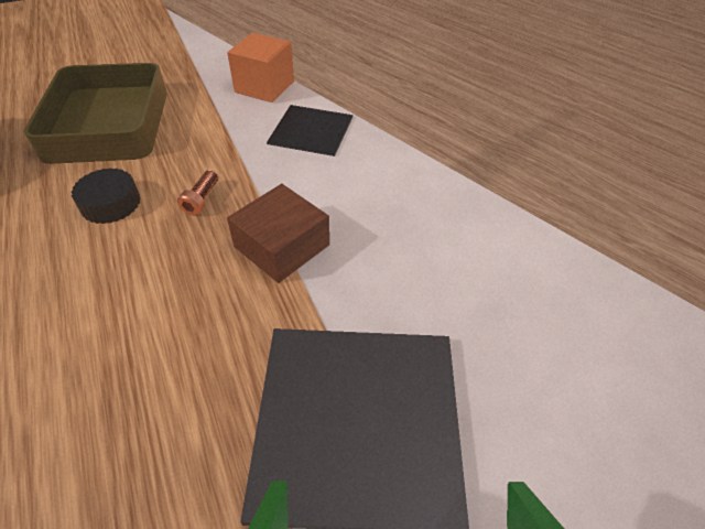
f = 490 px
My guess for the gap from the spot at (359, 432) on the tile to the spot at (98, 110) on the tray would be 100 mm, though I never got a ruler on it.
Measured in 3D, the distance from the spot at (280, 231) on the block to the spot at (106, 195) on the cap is 117 mm.
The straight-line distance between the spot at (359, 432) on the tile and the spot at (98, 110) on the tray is 317 mm.
